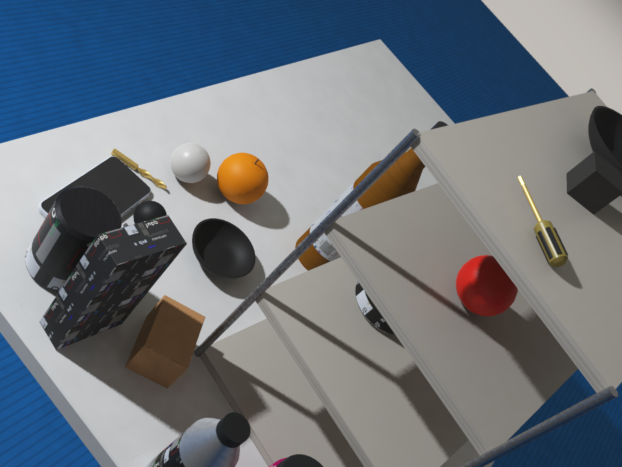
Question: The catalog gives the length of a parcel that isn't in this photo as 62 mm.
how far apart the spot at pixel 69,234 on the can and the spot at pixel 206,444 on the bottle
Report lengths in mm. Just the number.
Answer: 261

